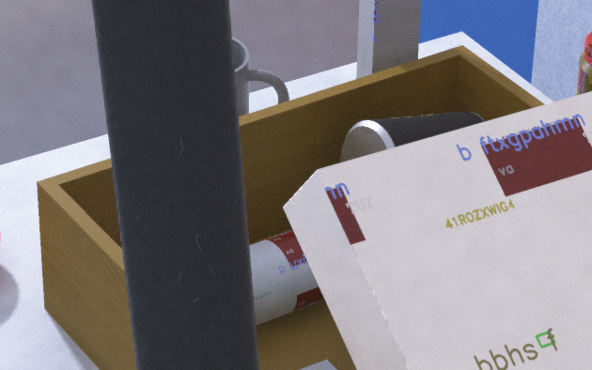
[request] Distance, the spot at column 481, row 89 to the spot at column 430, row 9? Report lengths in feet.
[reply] 6.4ft
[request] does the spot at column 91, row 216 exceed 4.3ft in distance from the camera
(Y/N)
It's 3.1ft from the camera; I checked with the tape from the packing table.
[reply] N
